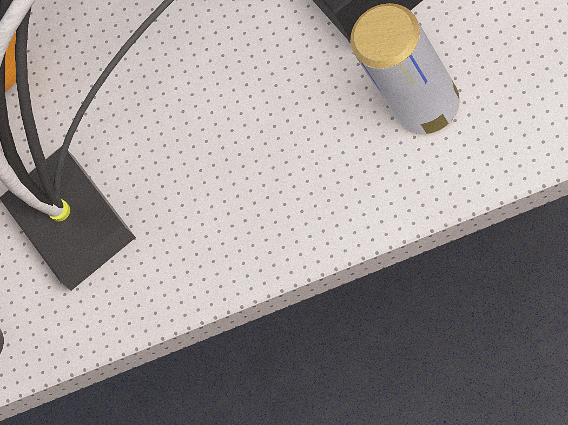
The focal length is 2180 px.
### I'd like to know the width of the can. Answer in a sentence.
The physical width of the can comes out to 5 cm.

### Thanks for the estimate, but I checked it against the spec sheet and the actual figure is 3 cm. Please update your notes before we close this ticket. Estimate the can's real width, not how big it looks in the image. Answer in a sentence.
The can measures 3 cm across.

